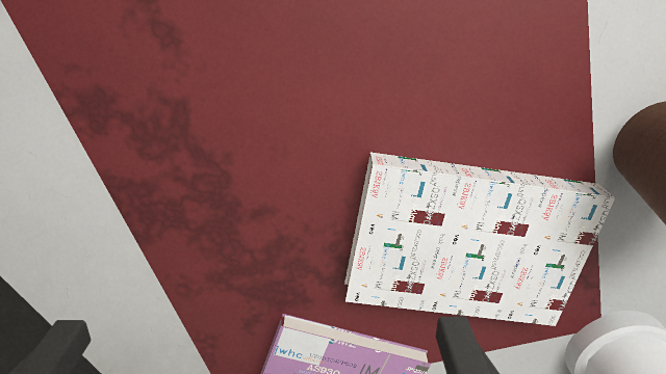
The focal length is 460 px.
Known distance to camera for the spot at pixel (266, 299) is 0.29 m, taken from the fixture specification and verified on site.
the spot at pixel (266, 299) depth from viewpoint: 0.29 m.
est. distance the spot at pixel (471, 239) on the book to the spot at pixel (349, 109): 0.1 m.
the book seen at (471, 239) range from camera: 0.25 m.
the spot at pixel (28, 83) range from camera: 0.23 m.
